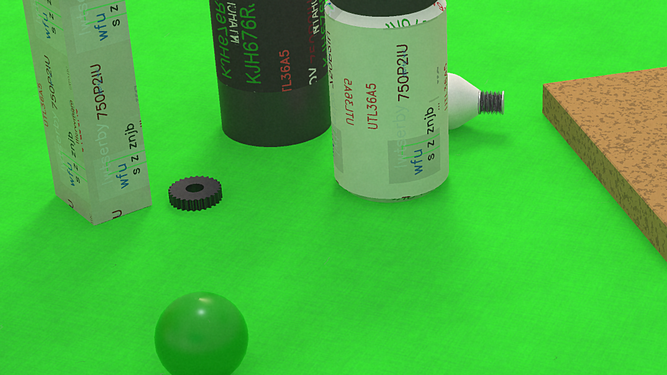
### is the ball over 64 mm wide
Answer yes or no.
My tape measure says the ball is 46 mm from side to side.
No

